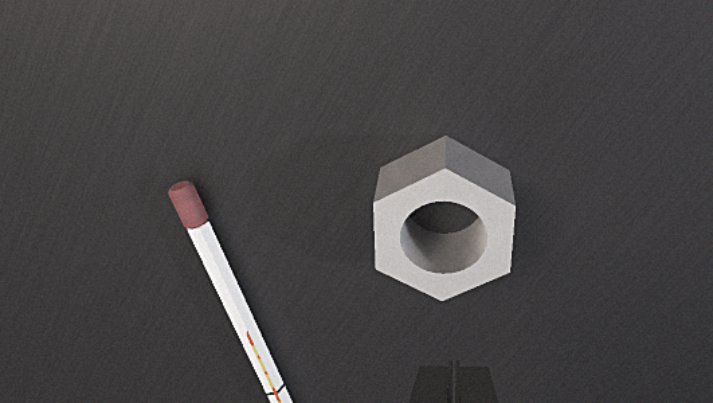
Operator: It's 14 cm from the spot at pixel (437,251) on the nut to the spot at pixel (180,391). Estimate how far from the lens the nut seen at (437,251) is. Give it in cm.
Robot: That's 22.8 cm.
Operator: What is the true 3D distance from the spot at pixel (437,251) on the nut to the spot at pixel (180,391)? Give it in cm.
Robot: It's 14 cm.
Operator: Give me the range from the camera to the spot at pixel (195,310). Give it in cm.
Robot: 27.1 cm.
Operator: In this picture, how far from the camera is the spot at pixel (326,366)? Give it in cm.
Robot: It's 27.9 cm away.
